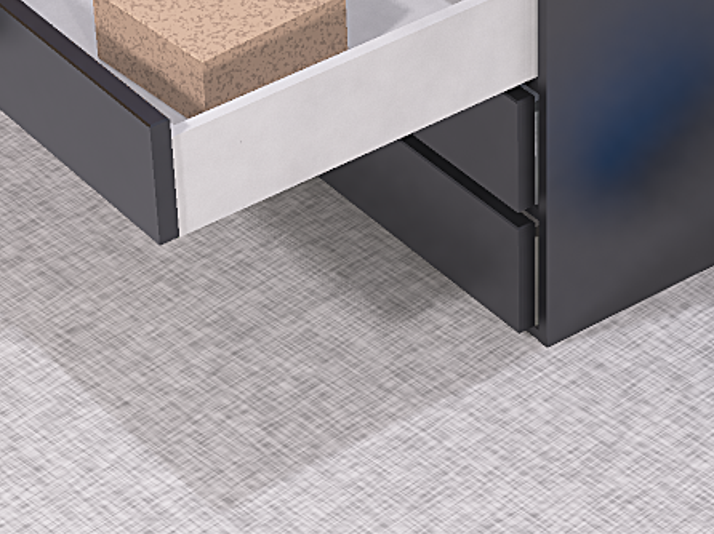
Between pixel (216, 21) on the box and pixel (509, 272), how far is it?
0.8 ft
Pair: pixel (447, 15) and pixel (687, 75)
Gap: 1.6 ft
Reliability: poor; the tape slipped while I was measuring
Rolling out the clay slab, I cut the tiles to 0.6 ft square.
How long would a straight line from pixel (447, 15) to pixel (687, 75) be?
0.6 ft
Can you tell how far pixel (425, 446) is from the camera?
6.1 ft
